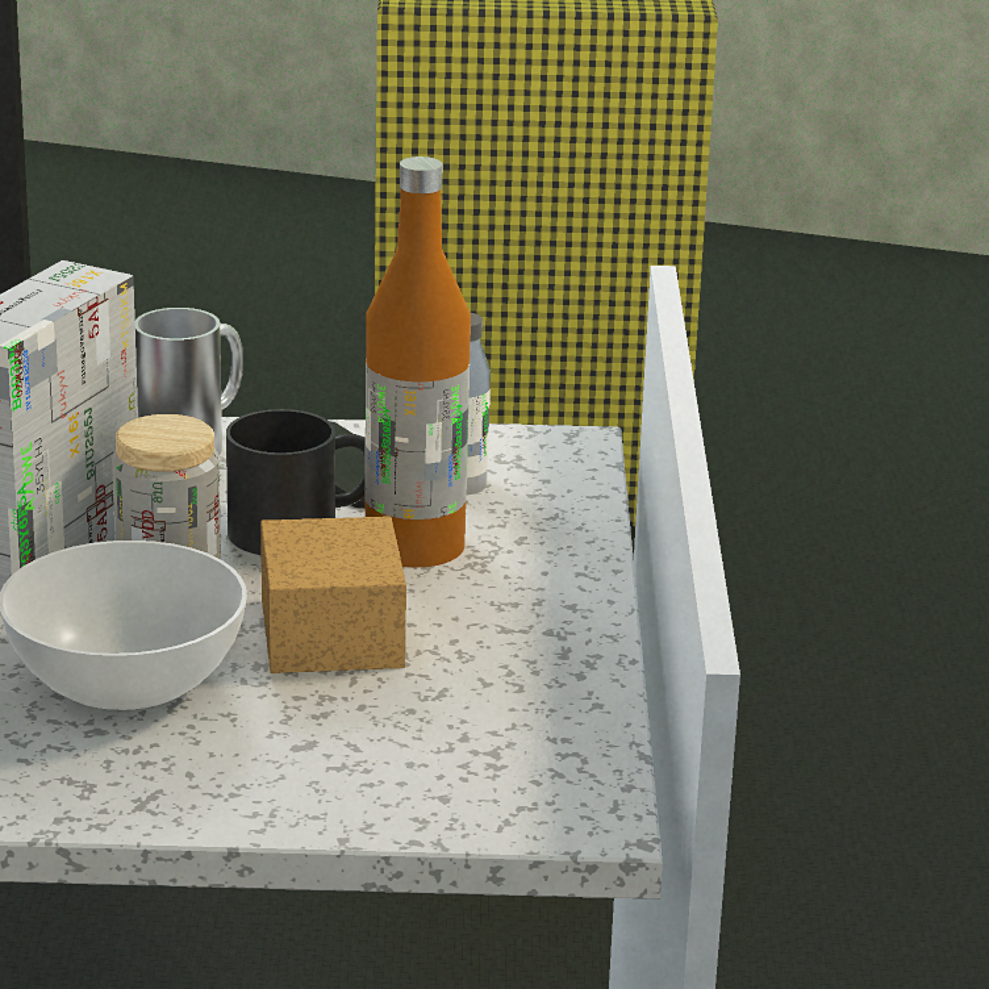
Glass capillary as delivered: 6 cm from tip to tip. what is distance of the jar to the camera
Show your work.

Actual size ≈ 7.5 cm
Edges: (114, 488), (219, 485)
Apparent size = √((219 − 114)² + (488 − 485)²) = 105 px
Focal length ≈ 2740 px
Distance from the camera = focal length × actual size ÷ apparent size = 2740 × 7.5 ÷ 105 = 195.7 cm
